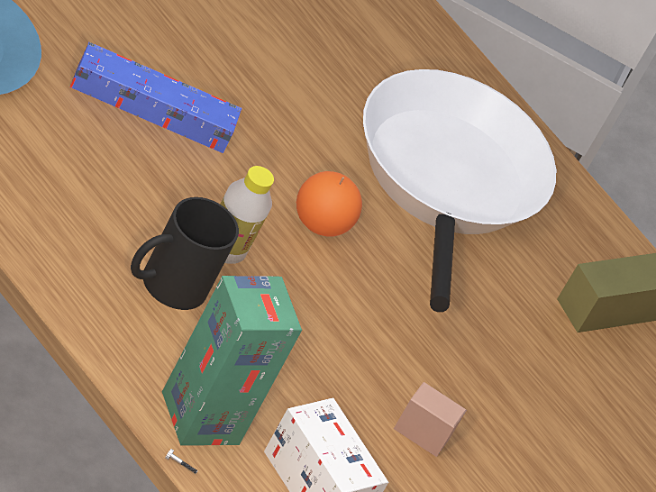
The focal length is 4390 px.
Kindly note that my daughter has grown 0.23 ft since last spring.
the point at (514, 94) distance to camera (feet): 17
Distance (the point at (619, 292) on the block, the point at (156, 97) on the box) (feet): 2
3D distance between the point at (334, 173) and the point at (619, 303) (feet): 1
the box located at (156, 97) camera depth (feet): 16
